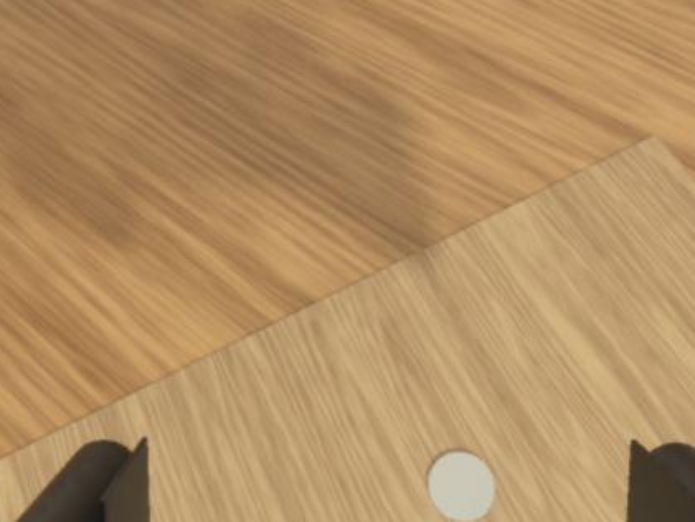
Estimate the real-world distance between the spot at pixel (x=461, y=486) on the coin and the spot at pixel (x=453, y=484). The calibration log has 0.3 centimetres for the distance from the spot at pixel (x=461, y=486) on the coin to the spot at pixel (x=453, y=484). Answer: 0.3 centimetres
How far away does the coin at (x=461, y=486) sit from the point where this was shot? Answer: 25.4 centimetres
